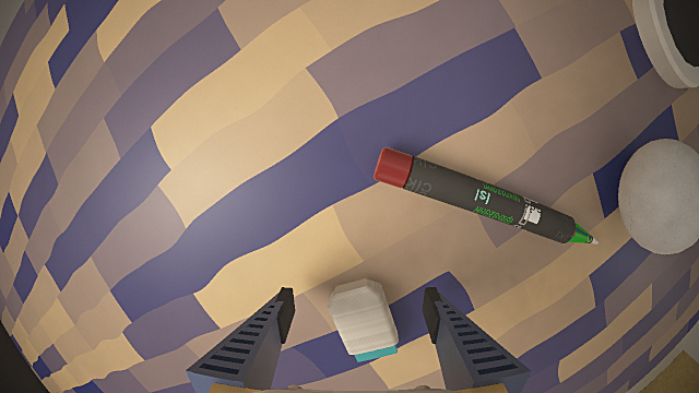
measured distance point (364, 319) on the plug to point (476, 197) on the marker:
3 inches
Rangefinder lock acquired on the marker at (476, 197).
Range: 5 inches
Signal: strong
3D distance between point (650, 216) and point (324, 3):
8 inches
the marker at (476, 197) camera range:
5 inches
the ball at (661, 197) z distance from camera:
3 inches
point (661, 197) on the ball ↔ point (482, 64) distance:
5 inches
